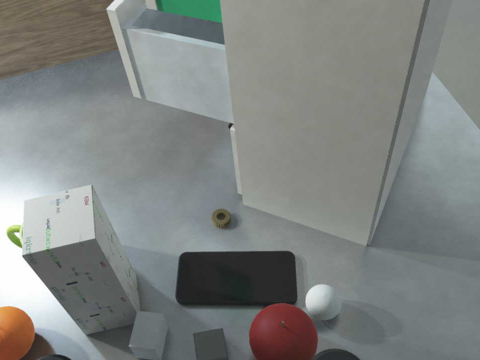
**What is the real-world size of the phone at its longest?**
approx. 147mm

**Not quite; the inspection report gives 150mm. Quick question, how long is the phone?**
150mm

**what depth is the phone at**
approx. 651mm

